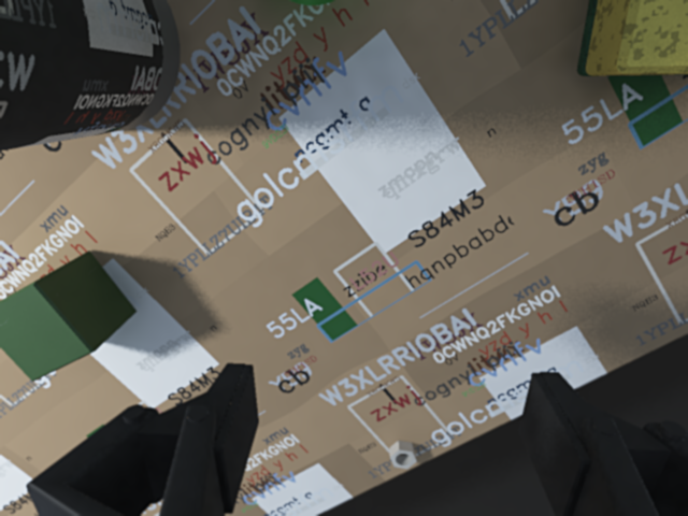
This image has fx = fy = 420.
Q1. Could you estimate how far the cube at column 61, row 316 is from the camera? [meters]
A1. approx. 0.17 m

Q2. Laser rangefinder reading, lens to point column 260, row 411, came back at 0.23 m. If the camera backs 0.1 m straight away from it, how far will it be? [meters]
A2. 0.33 m

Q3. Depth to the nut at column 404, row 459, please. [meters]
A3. approx. 0.23 m

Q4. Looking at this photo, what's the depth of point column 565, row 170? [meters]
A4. approx. 0.17 m

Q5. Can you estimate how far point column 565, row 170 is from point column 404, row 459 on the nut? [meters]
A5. approx. 0.17 m

